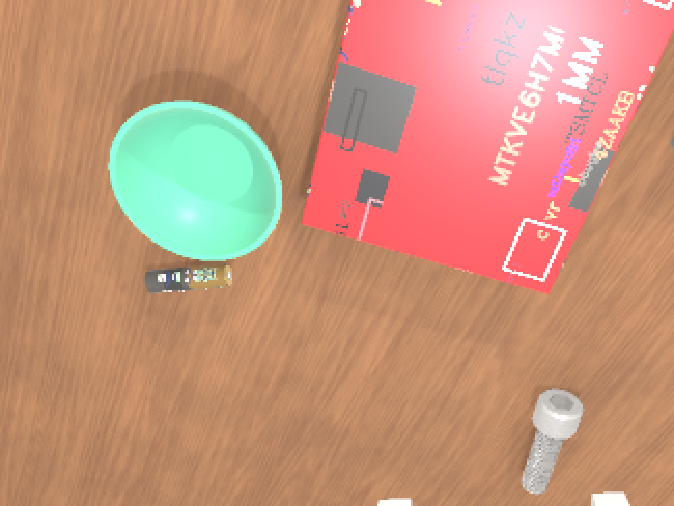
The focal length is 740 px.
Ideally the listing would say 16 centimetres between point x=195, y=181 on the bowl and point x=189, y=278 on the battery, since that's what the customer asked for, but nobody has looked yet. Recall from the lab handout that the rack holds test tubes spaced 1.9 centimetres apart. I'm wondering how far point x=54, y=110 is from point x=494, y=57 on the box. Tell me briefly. 24 centimetres
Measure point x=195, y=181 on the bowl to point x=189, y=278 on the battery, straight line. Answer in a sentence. It comes to 6.1 centimetres.
